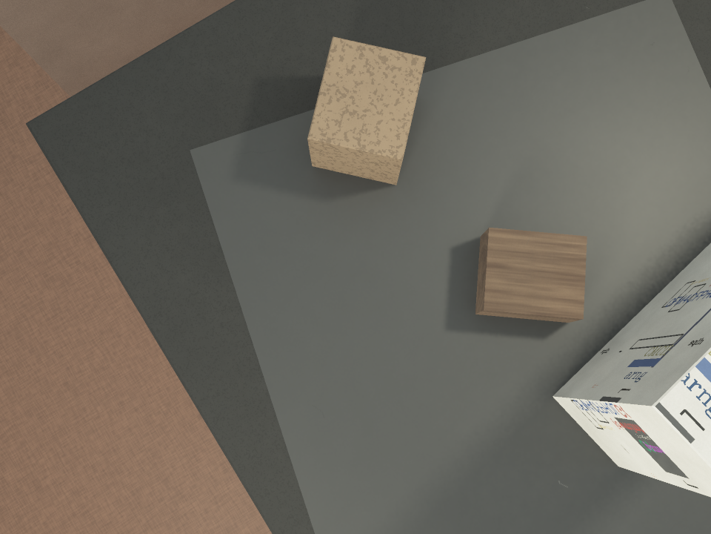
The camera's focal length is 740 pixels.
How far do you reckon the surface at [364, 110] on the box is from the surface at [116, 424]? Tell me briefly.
approx 1107mm
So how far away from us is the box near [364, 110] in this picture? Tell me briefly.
Close to 449mm.
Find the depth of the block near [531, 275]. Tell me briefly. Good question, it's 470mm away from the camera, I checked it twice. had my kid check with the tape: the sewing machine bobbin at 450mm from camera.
470mm, going by the figure you gave.
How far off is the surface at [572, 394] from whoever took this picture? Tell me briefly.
It's 452mm away.
